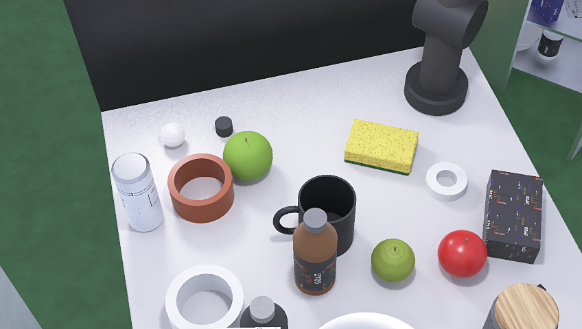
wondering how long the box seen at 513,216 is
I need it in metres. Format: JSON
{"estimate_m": 0.13}
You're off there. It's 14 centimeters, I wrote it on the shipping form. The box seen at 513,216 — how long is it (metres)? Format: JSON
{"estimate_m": 0.14}
